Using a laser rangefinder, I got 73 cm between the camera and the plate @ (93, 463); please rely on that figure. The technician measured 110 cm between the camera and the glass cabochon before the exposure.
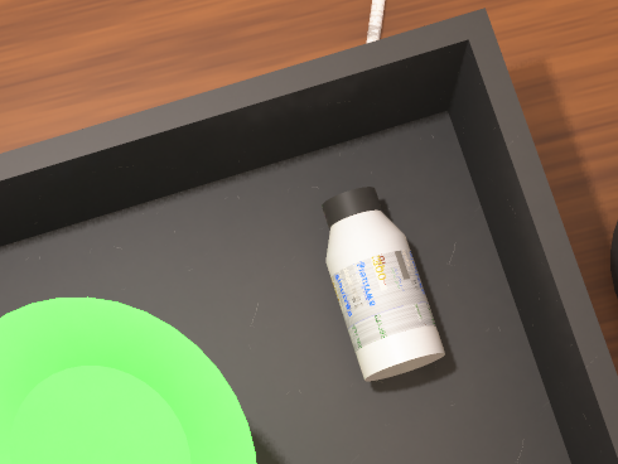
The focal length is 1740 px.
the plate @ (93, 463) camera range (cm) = 73
